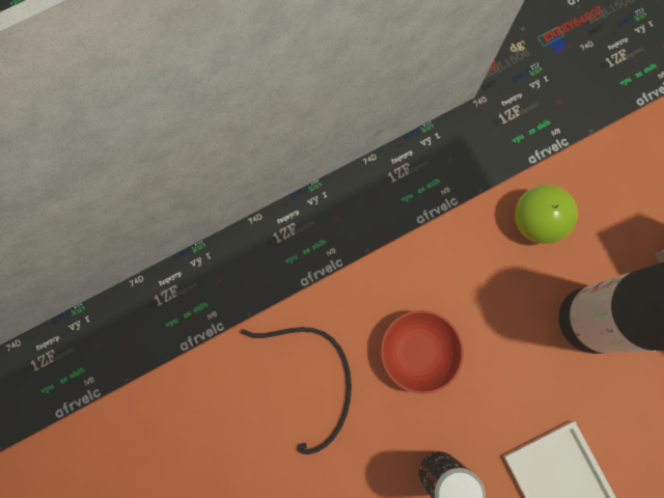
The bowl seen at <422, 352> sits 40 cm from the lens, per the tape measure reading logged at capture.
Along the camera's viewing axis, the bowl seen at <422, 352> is 40 cm out.
